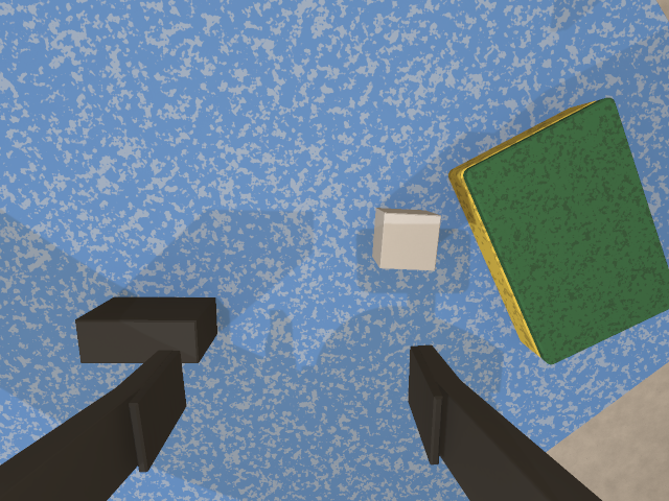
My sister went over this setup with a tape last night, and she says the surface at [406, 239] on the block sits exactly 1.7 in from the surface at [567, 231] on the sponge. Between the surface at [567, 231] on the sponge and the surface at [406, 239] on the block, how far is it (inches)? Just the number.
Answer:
1.7
